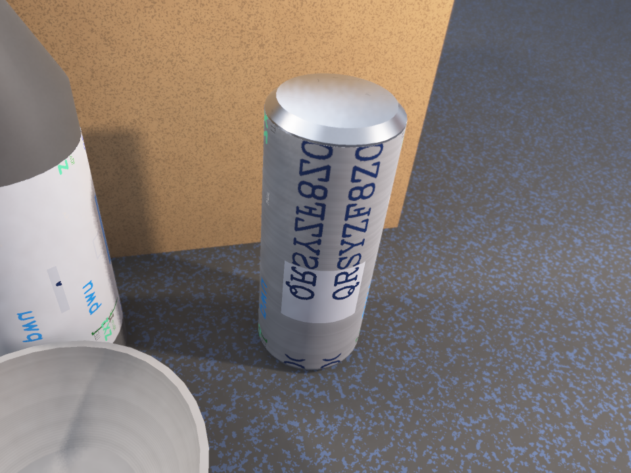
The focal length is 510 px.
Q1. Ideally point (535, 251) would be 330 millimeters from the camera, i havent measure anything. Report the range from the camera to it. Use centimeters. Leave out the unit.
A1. 34.3

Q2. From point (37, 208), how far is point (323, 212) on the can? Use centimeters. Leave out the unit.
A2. 9.8

